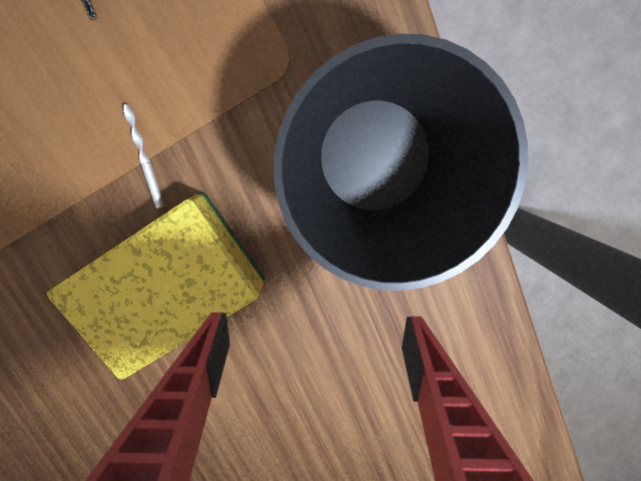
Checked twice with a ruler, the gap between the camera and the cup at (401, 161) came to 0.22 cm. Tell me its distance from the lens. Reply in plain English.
About 0.224 m, going by the photo. Is 0.22 cm a typo?
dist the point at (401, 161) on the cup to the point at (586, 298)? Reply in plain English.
It comes to 1.176 m.
